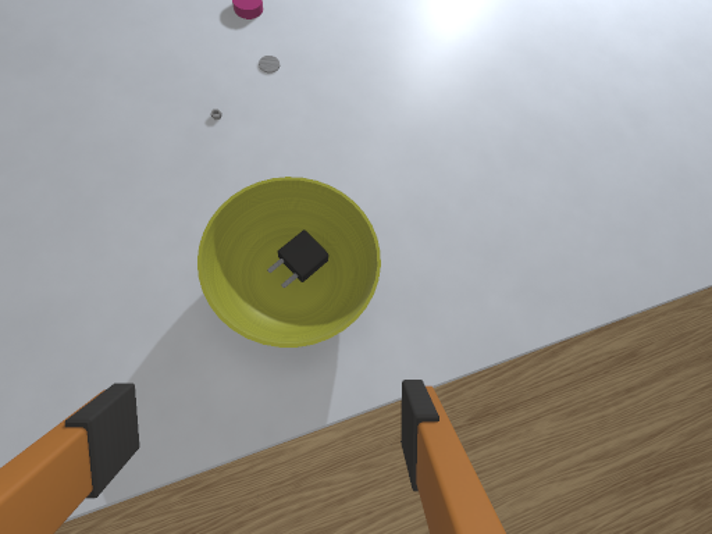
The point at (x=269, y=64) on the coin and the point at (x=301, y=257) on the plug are 24.3 cm apart.
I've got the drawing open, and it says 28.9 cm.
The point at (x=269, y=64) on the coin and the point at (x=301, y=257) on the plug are 28.9 cm apart.
